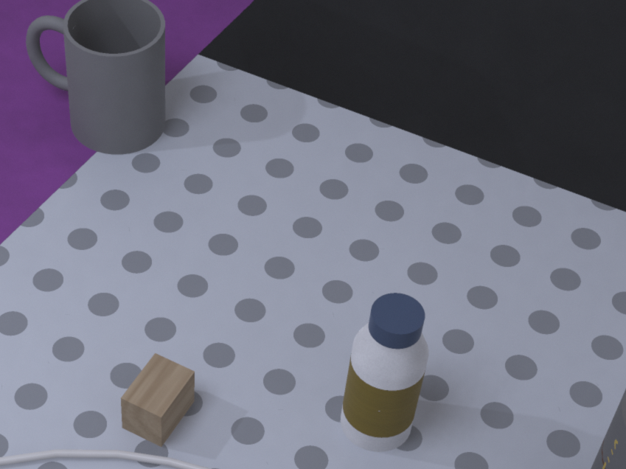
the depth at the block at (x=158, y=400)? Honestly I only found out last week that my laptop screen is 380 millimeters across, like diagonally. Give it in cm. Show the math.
Actual size: about 3.8 cm
Edge pixels: (133, 381), (182, 416)
Size in pixels = sqrt((182 - 133)^2 + (416 - 381)^2) = 60 px
Focal length: about 1340 px
Depth = focal length * actual size / size in pixels = 1340 * 3.8 / 60 = 84.9 cm
